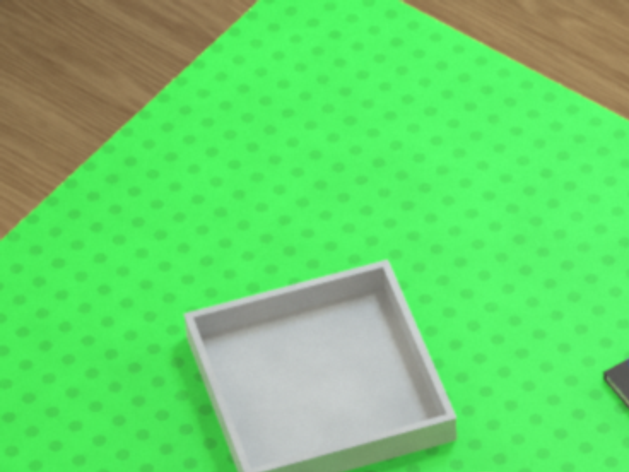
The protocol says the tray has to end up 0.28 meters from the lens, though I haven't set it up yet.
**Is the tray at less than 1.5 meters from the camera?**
No.

